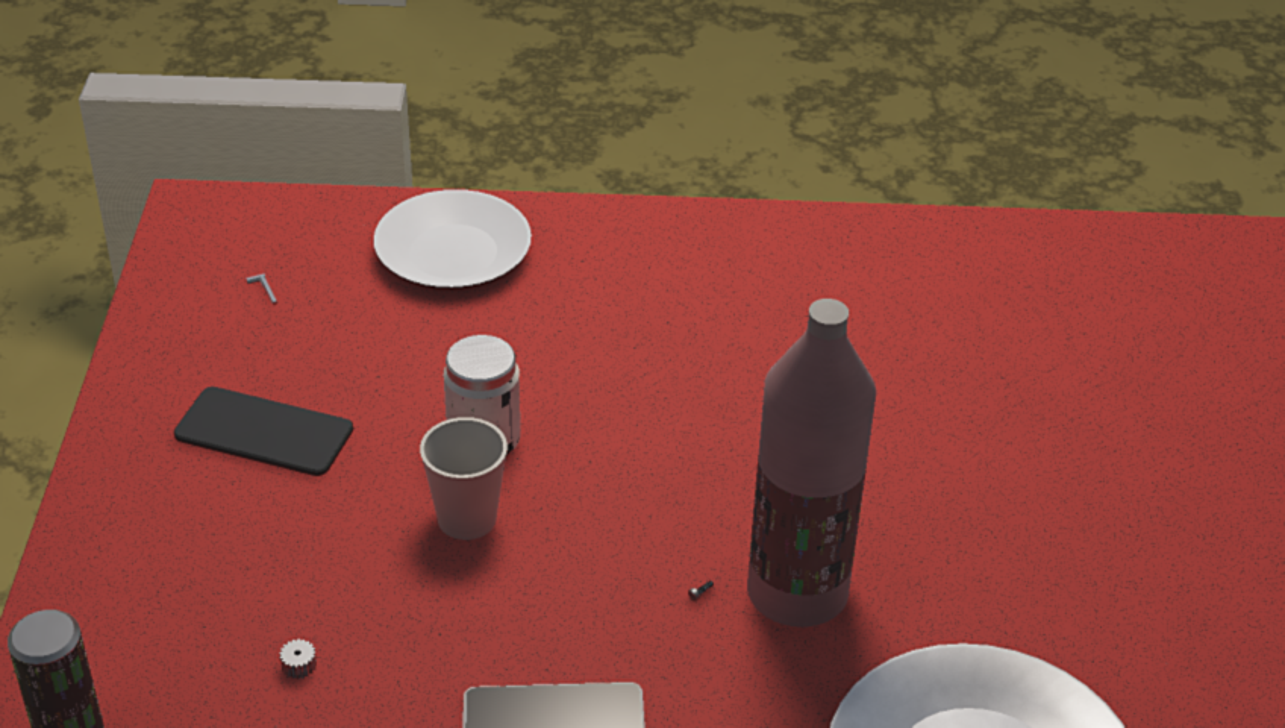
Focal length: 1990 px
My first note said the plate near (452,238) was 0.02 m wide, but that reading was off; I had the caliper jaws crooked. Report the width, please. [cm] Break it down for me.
Depth ≈ 203.4 cm
Endpoints: (375, 238), (529, 238)
Size in the image = 529 - 375 = 154 px
Actual size = depth * size in the image / focal length = 203.4 * 154 / 1990 = 15.7 cm
